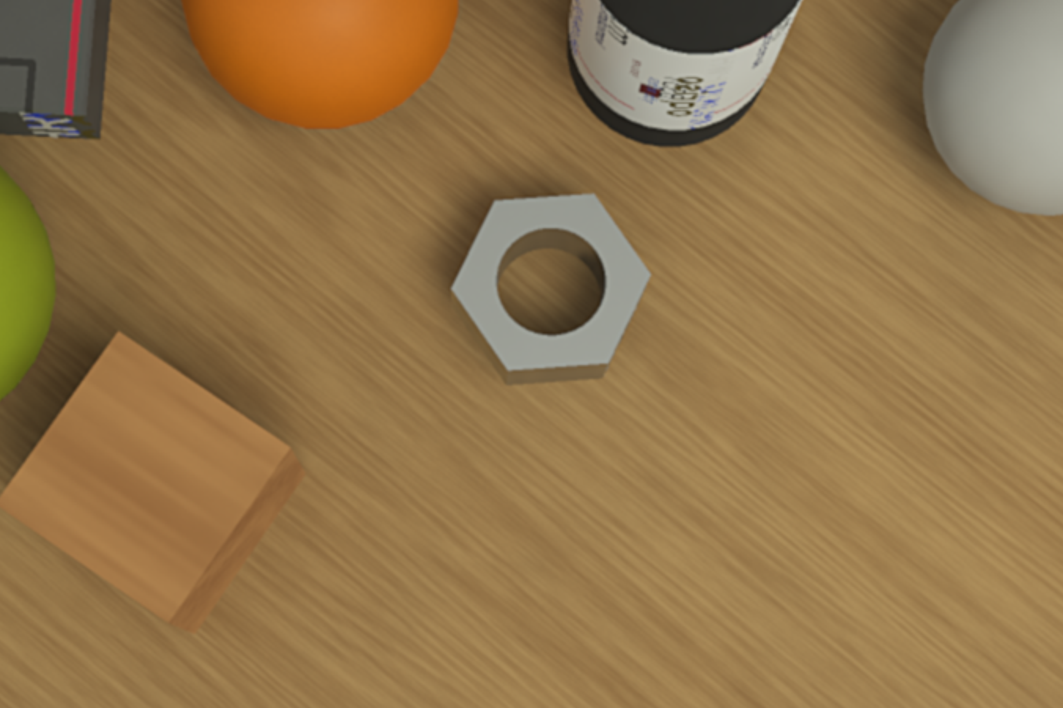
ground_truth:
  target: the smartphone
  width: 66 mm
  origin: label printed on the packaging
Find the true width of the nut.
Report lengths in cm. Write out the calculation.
Depth ≈ 48.4 cm
Edges: (470, 249), (626, 327)
Apparent size = √((626 - 470)² + (327 - 249)²) = 174 px
Focal length ≈ 2180 px
Real size = depth · apparent size / focal length = 48.4 · 174 / 2180 = 3.9 cm
